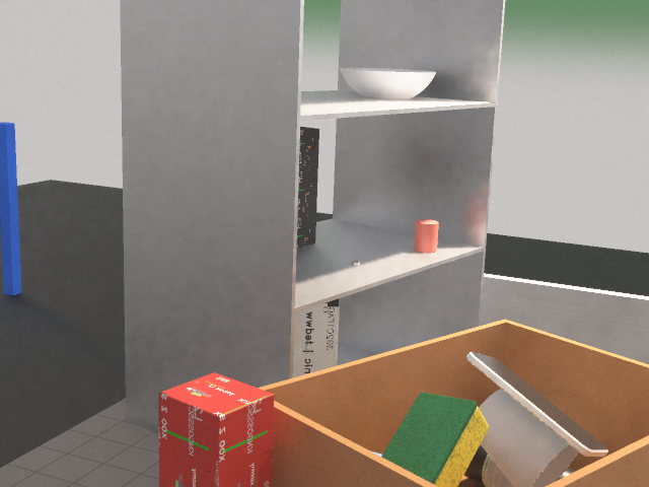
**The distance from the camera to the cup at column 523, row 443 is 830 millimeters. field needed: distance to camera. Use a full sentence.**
Measured from the camera, the cup at column 523, row 443 is 830 millimeters away.

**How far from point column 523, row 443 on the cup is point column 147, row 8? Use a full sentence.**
A string stretched from point column 523, row 443 on the cup to point column 147, row 8 would measure 600 millimeters.

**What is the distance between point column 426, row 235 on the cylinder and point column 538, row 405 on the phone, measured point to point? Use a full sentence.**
The vector from point column 426, row 235 on the cylinder to point column 538, row 405 on the phone has a length of 393 millimeters.

